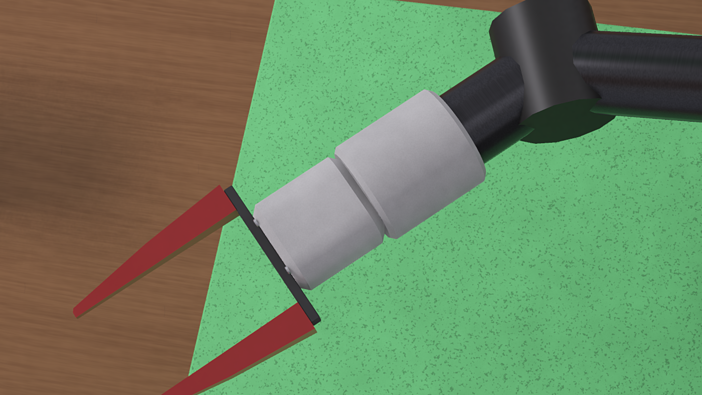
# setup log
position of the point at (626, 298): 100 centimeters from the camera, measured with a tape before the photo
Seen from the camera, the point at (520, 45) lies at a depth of 77 centimeters.
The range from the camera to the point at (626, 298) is 100 centimeters.
